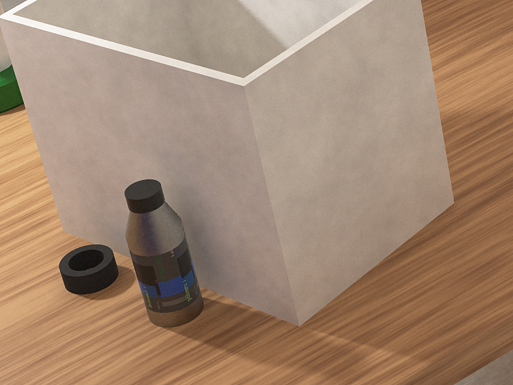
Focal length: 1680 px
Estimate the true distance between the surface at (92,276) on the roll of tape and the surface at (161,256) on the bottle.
0.12 m
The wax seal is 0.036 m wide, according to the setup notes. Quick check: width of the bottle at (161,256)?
0.05 m
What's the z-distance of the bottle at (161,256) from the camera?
1.34 m
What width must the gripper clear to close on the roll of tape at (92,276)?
0.05 m
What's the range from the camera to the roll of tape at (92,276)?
1.44 m
